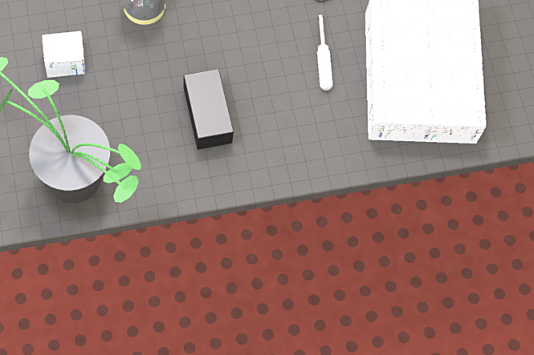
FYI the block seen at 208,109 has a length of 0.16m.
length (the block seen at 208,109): 0.16m.
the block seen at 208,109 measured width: 0.08m.
